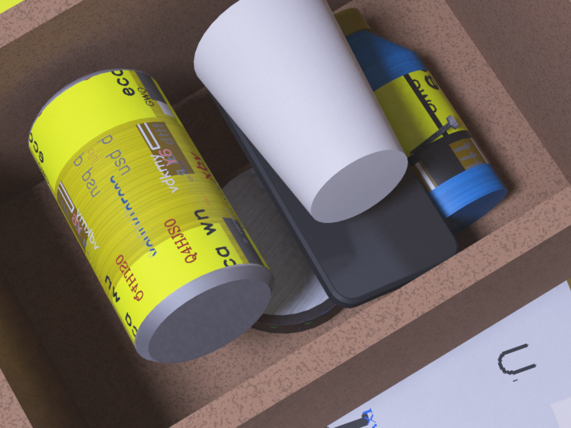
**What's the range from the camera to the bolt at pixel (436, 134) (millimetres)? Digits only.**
701

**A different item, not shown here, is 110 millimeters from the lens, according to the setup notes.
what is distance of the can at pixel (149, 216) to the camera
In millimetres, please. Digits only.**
608

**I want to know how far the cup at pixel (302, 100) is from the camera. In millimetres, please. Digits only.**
618

